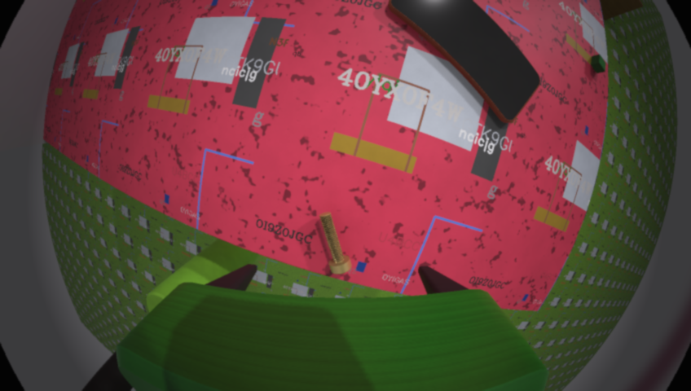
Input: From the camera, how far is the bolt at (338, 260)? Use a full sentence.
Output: The camera is separated from the bolt at (338, 260) by 19.3 cm.
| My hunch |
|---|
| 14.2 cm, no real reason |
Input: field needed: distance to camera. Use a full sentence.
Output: The camera is separated from the bolt at (338, 260) by 19.3 cm.
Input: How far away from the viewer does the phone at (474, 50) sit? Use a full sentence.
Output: The phone at (474, 50) sits 15.3 cm from the camera.
